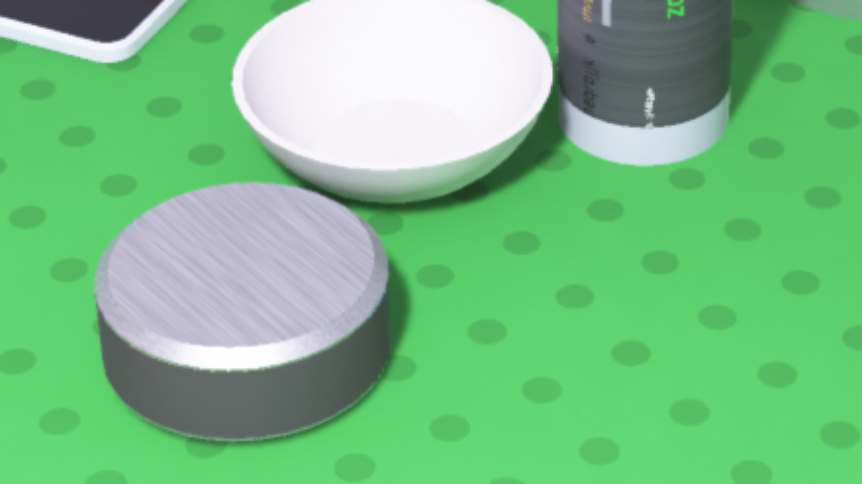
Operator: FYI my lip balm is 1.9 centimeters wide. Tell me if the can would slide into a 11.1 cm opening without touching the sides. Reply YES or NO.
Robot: YES
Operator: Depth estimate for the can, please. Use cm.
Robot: 85.3
